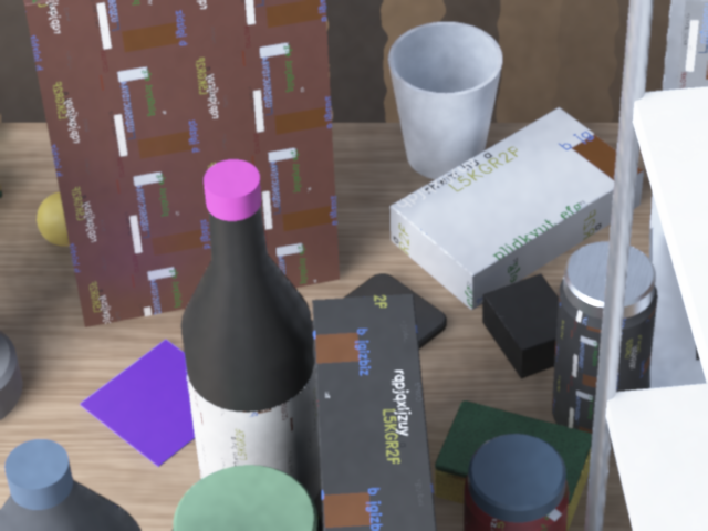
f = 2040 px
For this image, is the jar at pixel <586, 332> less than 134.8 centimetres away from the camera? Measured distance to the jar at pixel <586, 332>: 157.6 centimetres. Nope
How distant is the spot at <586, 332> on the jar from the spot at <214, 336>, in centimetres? 31.2 centimetres
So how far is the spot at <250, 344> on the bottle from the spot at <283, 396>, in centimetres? 6 centimetres
